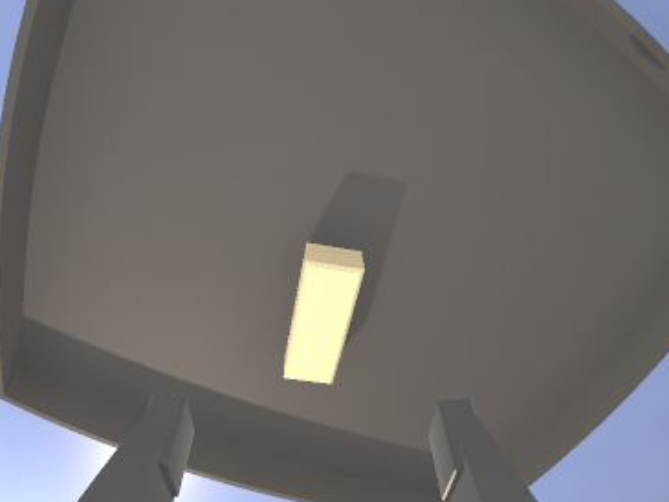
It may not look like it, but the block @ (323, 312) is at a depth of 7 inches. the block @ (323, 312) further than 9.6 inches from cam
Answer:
no
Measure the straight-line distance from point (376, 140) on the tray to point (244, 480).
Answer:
7.6 inches
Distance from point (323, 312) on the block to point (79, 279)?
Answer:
4.5 inches
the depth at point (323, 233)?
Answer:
7.1 inches
